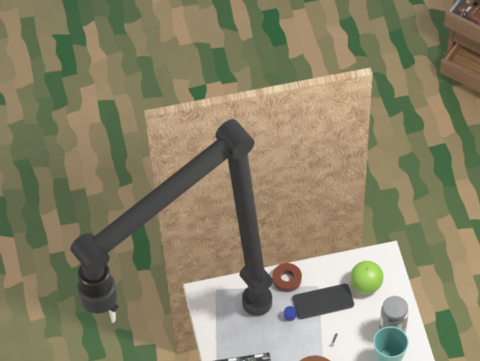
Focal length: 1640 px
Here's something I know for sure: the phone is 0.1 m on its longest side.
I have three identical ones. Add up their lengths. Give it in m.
0.3 m
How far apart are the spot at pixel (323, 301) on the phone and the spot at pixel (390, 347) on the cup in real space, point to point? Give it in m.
around 0.15 m
